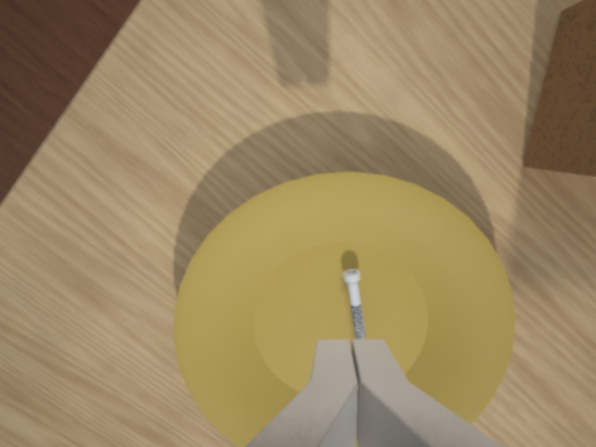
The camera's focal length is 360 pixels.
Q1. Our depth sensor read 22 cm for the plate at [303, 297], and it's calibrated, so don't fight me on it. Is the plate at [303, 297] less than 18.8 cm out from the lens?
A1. no

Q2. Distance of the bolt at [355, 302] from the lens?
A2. ~21.1 cm

